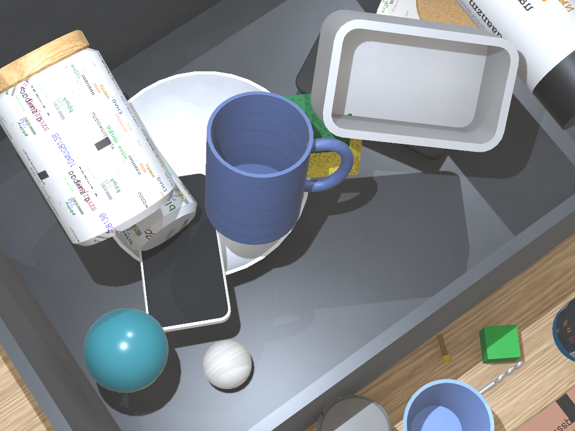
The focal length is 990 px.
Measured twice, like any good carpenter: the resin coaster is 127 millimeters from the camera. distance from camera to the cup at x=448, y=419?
around 867 millimeters
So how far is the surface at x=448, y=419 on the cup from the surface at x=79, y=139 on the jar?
around 409 millimeters
